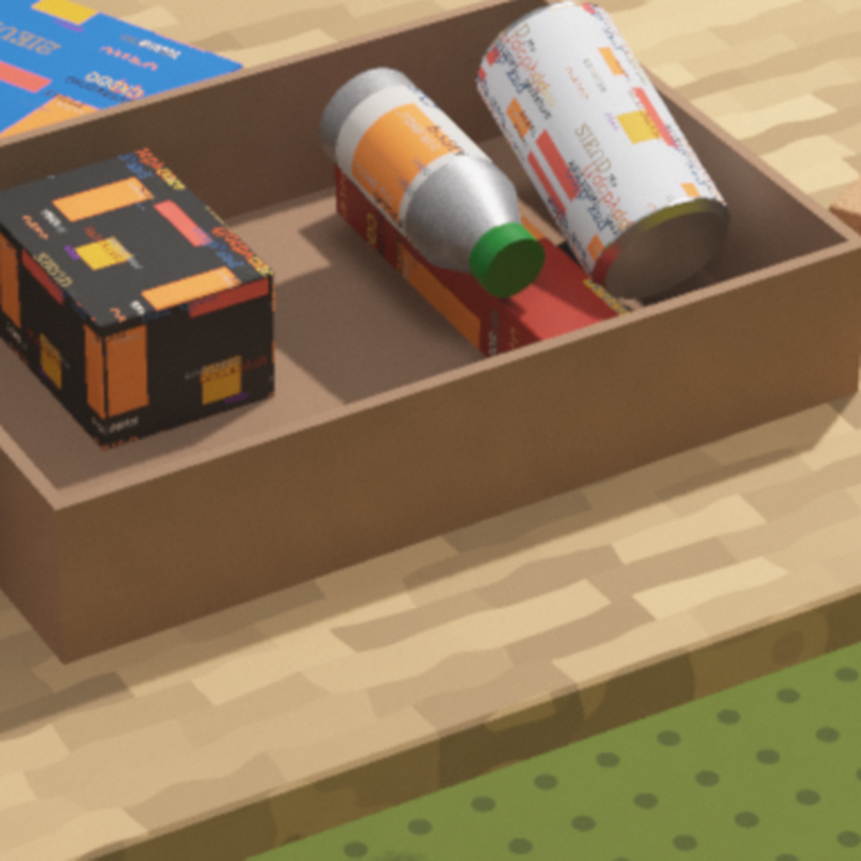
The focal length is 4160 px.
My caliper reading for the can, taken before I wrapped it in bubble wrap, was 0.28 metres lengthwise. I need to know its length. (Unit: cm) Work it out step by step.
True span = 28.0 cm, as given
So the length is 28.0 cm.
